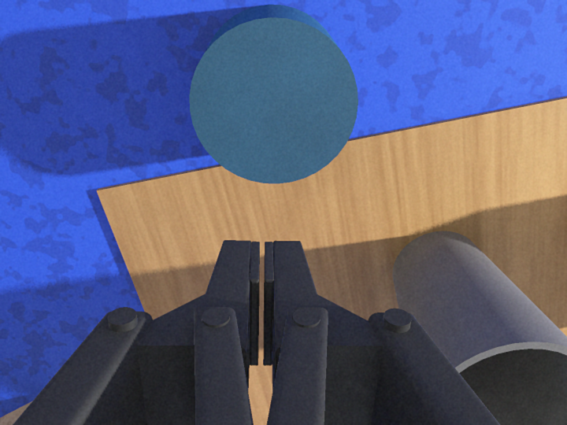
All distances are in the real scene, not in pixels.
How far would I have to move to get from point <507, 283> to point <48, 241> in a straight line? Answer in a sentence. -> Measured point to point, point <507, 283> and point <48, 241> are 21.6cm apart.
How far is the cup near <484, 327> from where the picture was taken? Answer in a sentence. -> The depth of the cup near <484, 327> is 18.6cm.
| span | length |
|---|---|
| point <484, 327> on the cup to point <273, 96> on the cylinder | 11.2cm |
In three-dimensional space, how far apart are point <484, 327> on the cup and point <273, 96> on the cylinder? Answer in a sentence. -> Going straight from point <484, 327> on the cup to point <273, 96> on the cylinder covers 11.2cm.
